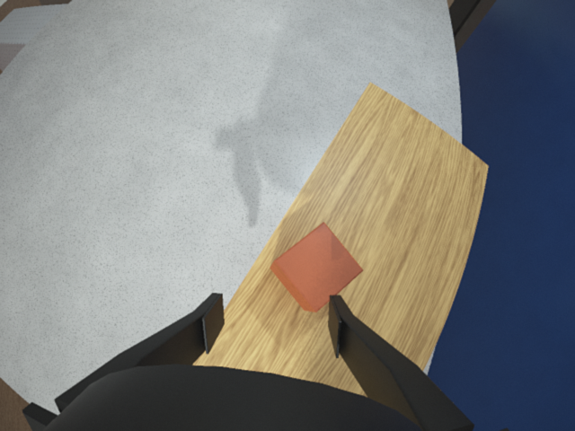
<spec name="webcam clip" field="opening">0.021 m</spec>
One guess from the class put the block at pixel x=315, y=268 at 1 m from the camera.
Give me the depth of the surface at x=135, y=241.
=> 0.25 m
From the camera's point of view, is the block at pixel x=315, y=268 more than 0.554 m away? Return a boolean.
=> False
